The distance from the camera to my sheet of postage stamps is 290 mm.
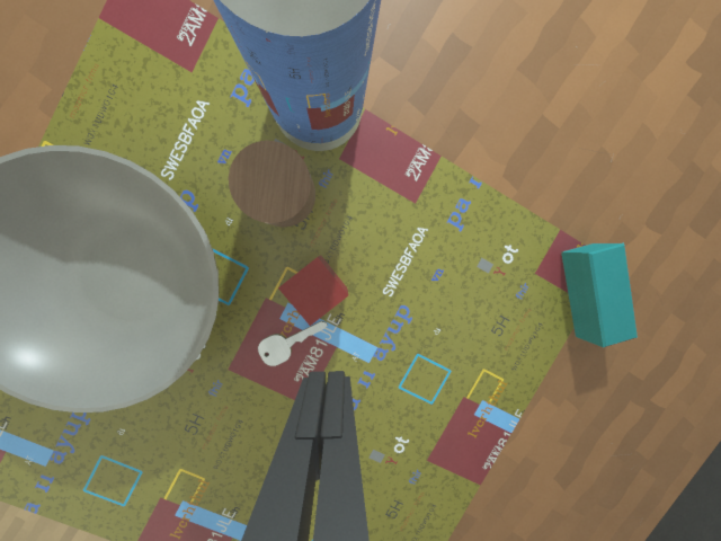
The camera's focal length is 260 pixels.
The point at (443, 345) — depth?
approximately 220 mm

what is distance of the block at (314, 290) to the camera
approximately 175 mm

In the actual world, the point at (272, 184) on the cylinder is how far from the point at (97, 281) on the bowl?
approximately 151 mm

